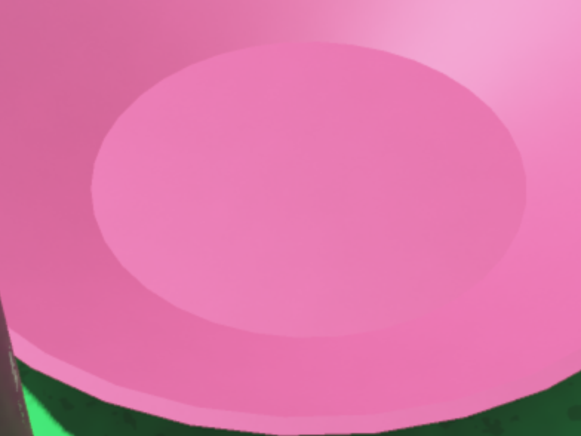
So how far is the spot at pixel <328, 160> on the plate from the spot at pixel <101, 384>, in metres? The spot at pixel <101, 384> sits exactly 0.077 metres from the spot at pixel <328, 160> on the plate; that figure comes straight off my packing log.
0.077
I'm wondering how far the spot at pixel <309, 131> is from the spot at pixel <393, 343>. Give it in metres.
0.058
